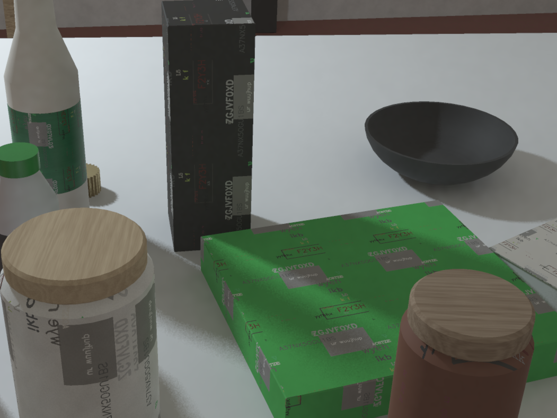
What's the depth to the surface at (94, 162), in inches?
34 in

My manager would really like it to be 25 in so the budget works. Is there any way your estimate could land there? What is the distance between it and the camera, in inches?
34 in

